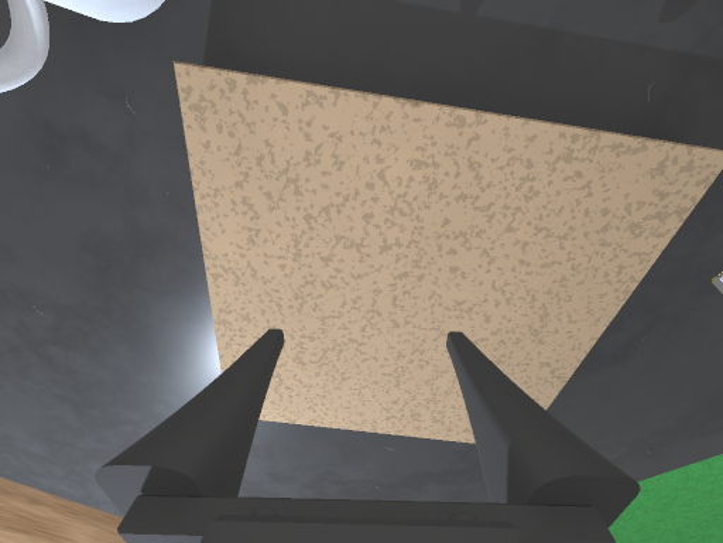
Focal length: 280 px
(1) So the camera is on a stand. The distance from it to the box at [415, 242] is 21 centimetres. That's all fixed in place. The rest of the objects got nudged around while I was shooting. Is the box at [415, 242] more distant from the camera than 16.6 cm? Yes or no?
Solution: yes
